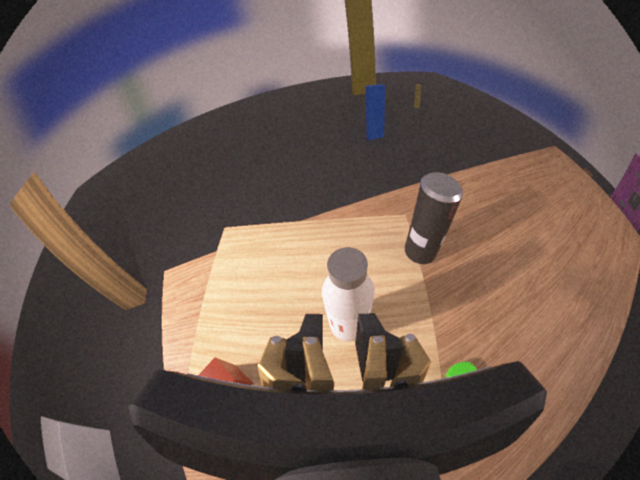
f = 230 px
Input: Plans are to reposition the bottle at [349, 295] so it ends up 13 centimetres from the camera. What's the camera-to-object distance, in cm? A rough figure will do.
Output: 17 centimetres
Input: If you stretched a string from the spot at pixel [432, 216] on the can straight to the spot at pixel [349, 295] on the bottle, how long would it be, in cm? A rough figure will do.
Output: 15 centimetres
